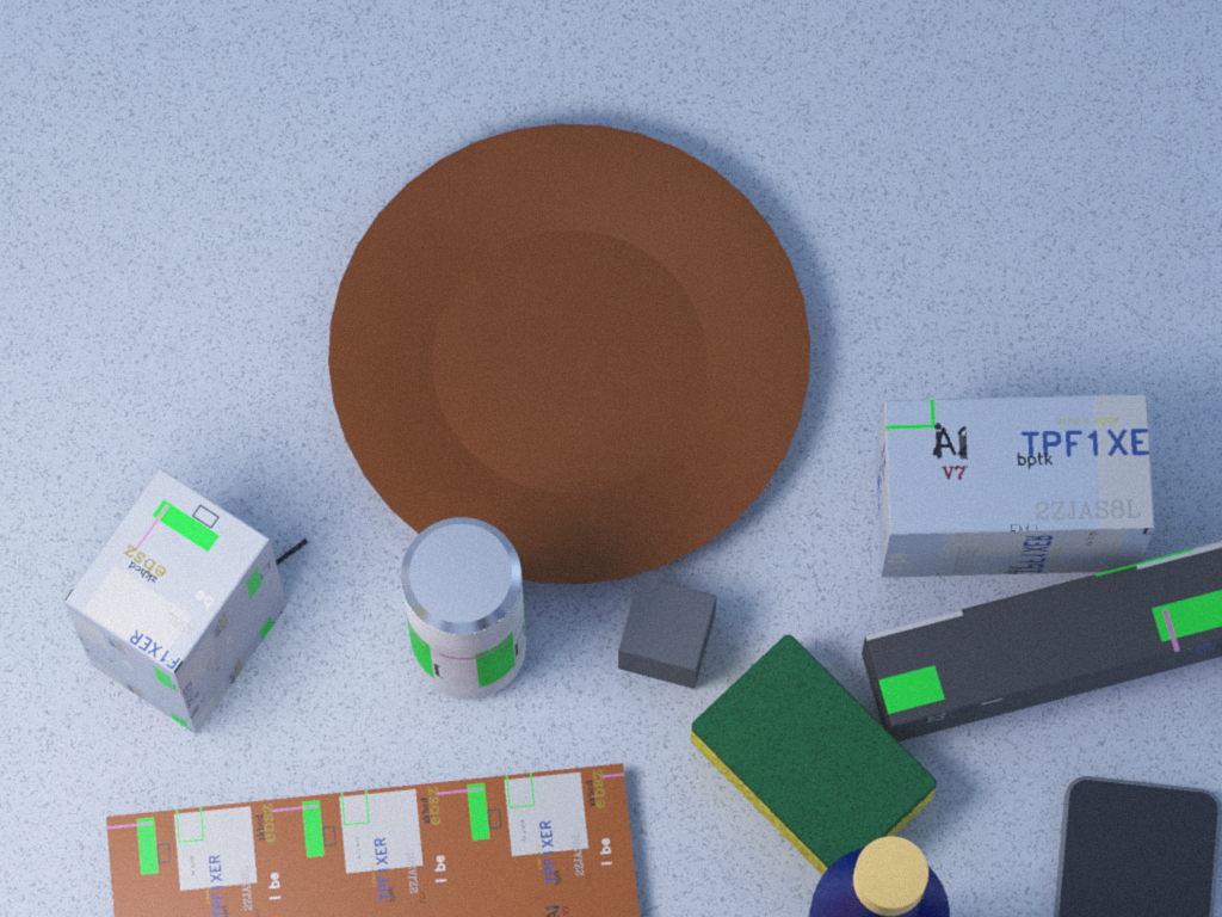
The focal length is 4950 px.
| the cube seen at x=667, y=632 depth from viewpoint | 2.26m |
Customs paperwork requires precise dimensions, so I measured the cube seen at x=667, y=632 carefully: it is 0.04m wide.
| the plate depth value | 2.48m |
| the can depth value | 2.3m |
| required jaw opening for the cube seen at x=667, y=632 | 0.04m |
